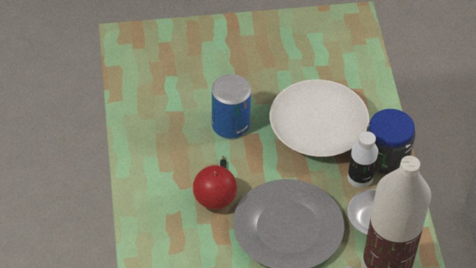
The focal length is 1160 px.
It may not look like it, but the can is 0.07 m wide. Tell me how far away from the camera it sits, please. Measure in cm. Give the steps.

Physical size = 7.0 cm (your figure)
Edge pixels: (211, 106), (250, 106)
Apparent size = 250 - 211 = 39 px
Distance from the camera = focal length * physical size / apparent size = 1160 * 7.0 / 39 = 208.2 cm
